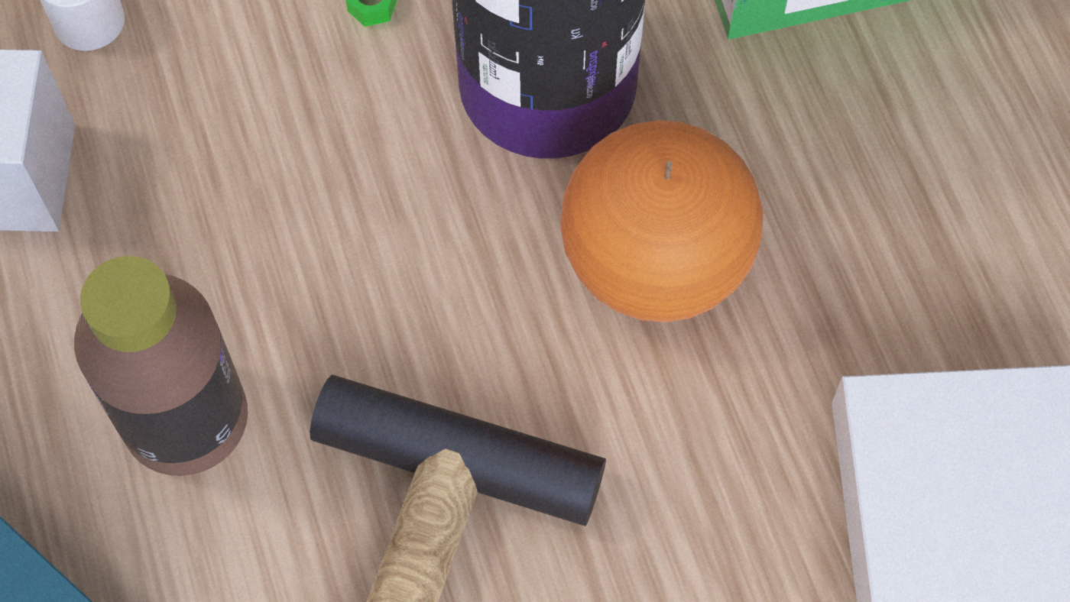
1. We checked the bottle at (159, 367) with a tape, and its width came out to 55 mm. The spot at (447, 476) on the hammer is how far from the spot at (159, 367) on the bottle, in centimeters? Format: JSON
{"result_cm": 13.3}
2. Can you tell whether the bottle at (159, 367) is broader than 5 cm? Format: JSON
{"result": true}
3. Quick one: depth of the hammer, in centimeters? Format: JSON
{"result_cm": 77.6}
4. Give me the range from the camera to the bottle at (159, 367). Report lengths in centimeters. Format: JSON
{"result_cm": 71.7}
